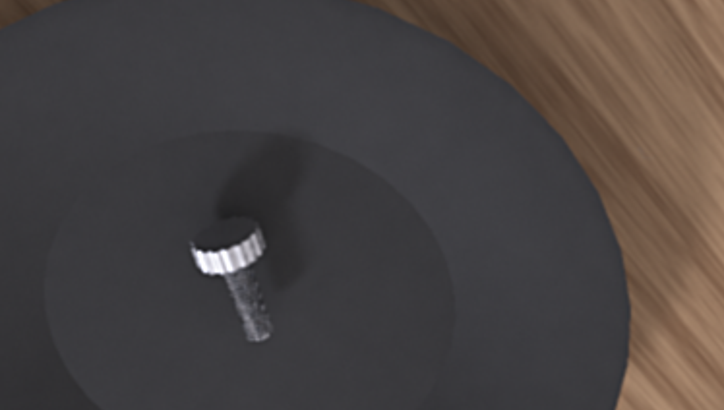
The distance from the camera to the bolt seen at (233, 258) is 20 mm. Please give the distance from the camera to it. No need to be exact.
That 20 mm doesn't fit this picture. I'd estimate 20 cm.
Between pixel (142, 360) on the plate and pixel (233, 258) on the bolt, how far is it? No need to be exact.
About 5 cm
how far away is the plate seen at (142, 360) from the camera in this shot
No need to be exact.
About 23 cm
